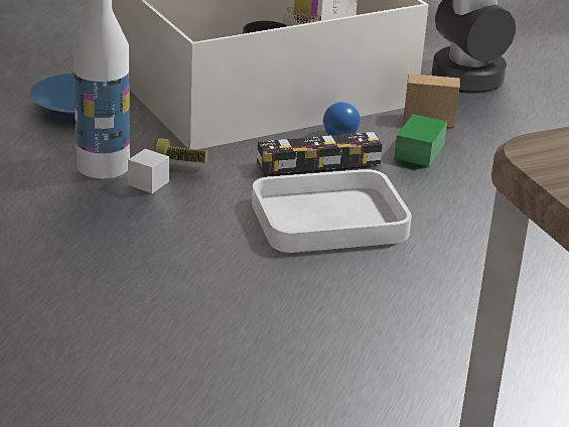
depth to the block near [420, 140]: 1.9m
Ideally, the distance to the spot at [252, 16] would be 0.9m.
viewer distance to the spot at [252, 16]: 2.2m
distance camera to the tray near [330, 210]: 1.8m
